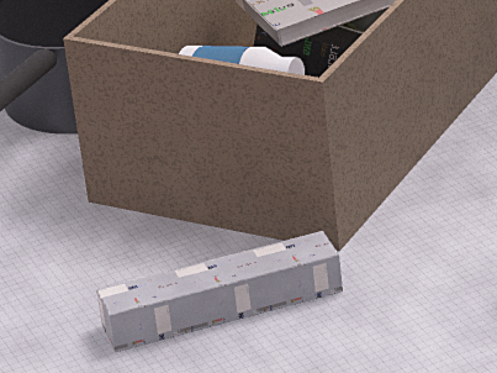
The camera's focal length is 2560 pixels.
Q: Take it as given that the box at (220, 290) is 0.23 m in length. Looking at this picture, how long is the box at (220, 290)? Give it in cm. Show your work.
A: Actual span = 23.0 cm (your figure)
No estimate is needed, so the answer is 23.0 cm.
